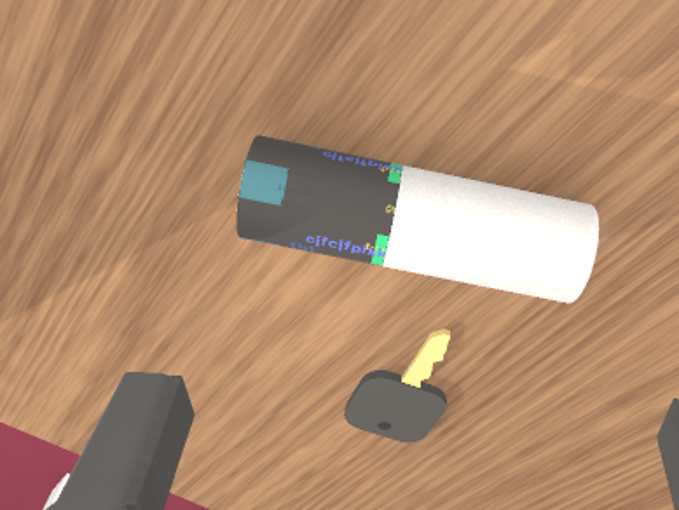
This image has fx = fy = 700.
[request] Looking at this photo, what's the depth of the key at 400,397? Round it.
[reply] Around 0.19 meters
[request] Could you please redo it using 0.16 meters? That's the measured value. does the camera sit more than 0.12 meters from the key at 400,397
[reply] Yes
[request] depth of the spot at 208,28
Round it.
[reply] Around 0.11 meters
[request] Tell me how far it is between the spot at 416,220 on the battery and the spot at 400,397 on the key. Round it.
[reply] Around 0.06 meters
